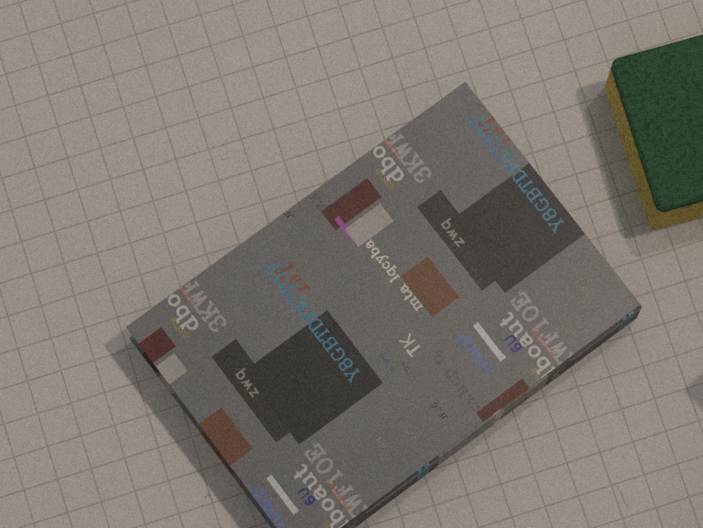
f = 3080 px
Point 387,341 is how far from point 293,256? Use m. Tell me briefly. roughly 0.05 m
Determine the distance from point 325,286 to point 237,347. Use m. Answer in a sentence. It comes to 0.05 m.
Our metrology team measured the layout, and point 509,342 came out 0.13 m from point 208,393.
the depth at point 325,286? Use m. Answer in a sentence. That's 1.32 m.
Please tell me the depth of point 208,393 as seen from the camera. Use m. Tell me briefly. Depth: 1.31 m.
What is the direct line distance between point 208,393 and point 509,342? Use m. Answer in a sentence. The answer is 0.13 m.
